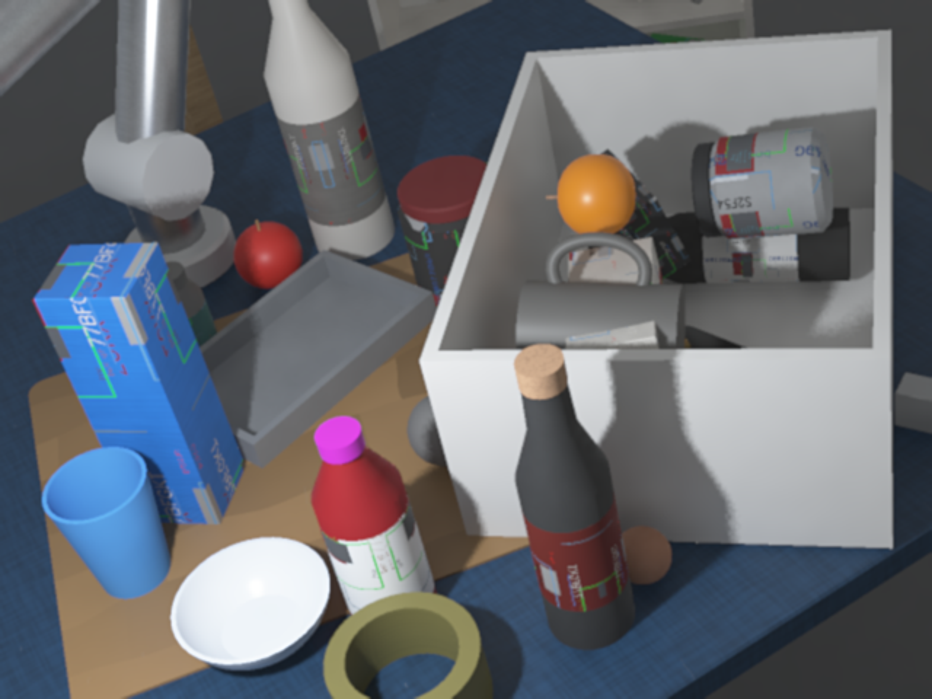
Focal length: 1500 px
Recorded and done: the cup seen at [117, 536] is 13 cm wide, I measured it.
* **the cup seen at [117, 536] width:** 13 cm
